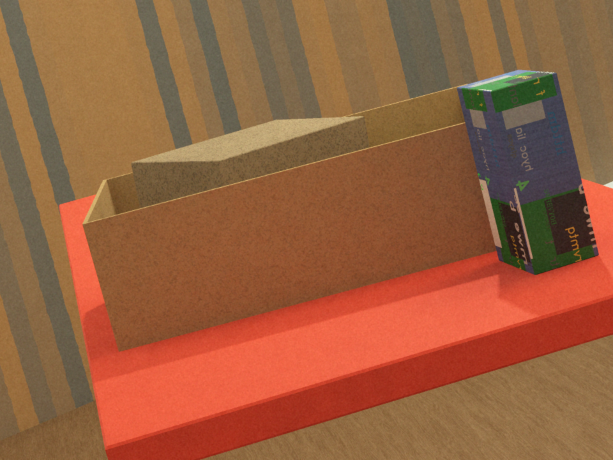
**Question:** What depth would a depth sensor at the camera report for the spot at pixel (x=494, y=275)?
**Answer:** 1.46 m

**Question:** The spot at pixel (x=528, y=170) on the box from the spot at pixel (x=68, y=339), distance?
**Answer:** 3.89 m

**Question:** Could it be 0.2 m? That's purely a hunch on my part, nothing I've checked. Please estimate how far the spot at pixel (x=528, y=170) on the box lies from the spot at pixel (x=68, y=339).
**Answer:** 3.89 m

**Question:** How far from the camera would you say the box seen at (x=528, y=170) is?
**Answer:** 1.41 m

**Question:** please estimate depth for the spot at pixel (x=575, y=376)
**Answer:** 4.19 m

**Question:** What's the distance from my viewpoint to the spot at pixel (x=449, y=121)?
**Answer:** 1.83 m

